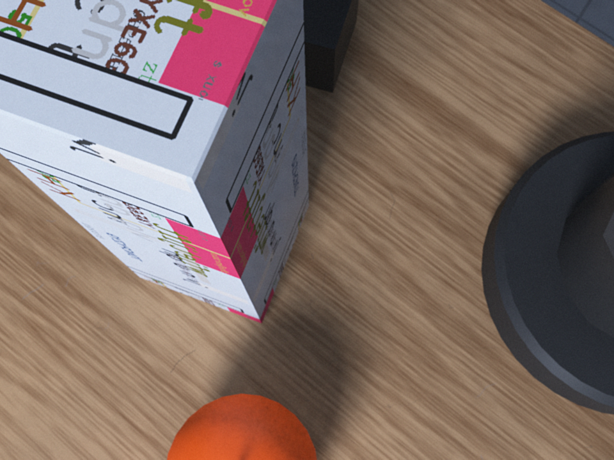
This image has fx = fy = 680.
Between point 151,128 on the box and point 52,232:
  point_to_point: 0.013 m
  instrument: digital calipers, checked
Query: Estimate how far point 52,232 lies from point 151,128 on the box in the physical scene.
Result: I think there's been a mix-up: it looks like 0.238 m, not 0.013 m.
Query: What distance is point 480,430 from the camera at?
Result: Approximately 0.342 m.
